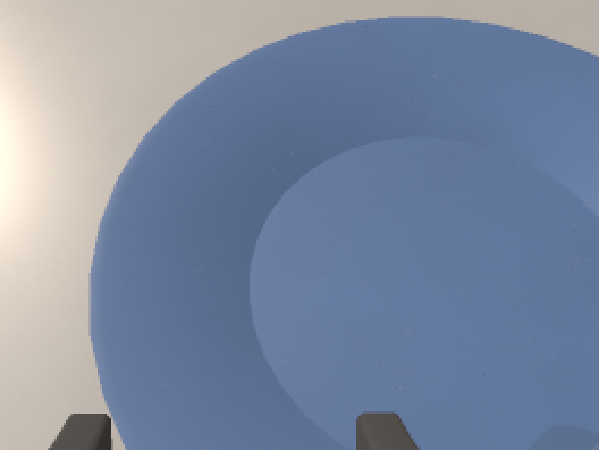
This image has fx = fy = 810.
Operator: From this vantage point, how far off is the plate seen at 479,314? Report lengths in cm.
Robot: 19.9 centimetres.
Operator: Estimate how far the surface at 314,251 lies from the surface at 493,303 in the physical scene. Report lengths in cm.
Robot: 4.5 centimetres.
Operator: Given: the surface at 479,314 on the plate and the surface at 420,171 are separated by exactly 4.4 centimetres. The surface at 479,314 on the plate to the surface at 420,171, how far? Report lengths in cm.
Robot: 4.4 centimetres.
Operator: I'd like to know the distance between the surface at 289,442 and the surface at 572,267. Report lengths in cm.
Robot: 8.4 centimetres.
